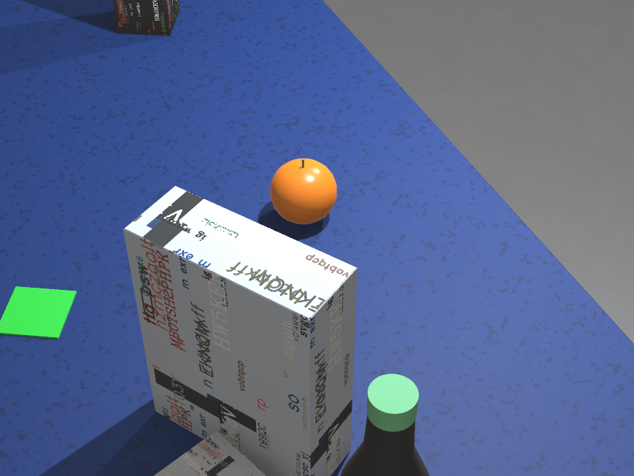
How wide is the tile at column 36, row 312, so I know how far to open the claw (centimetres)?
6.1cm
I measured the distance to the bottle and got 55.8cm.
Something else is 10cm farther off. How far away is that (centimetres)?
65.8cm
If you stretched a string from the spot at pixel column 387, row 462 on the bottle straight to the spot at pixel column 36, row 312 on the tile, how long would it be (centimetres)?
42.7cm
